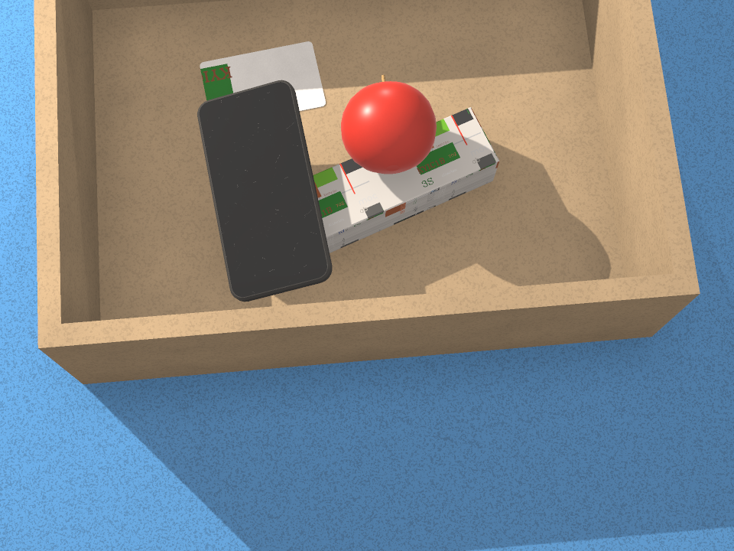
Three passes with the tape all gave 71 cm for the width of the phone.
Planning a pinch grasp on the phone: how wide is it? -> Roughly 71 millimetres. The 71 cm figure must have the wrong number or unit.
